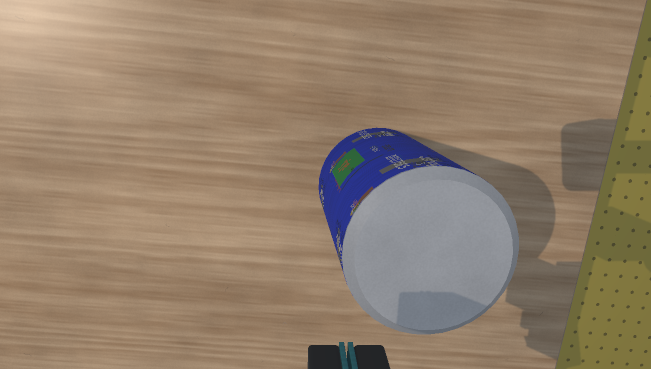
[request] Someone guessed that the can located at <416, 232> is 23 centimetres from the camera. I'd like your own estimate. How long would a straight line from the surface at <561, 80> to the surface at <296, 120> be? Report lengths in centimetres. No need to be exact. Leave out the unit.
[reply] 15
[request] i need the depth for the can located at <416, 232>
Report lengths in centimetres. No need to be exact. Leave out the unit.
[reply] 19
